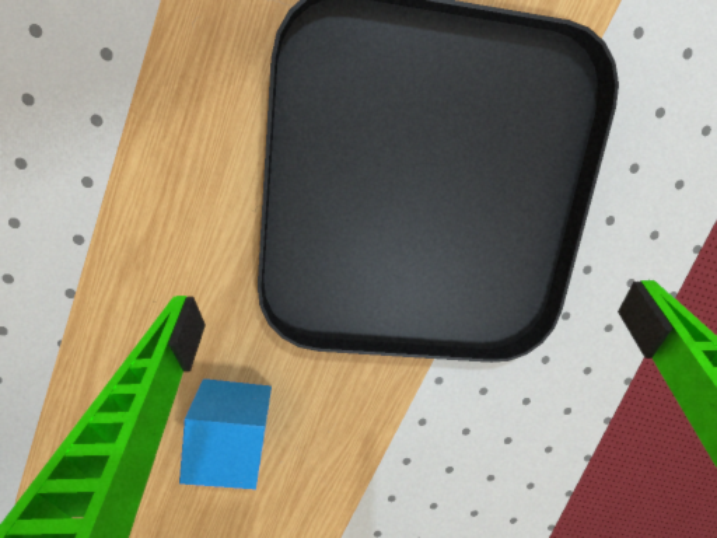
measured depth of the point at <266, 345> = 34.3 centimeters
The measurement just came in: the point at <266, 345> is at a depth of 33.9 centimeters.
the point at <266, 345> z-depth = 33.9 centimeters
